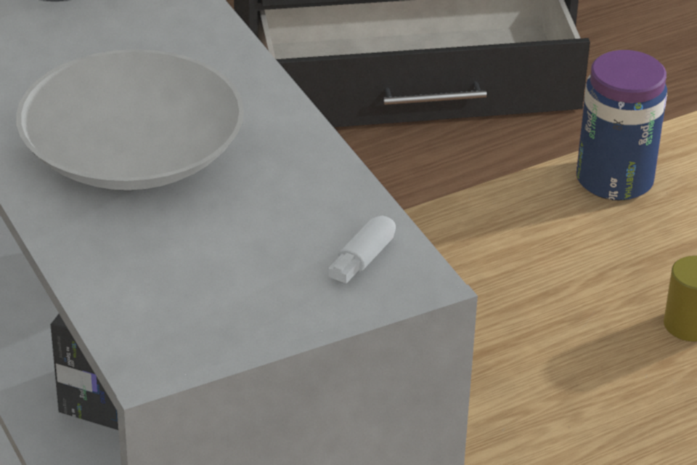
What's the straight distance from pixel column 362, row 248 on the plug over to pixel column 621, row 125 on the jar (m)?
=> 0.79
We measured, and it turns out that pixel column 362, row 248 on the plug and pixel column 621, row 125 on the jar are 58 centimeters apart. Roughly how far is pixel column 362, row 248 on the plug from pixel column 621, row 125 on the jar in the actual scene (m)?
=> 0.58
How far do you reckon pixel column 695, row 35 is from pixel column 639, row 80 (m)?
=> 1.211
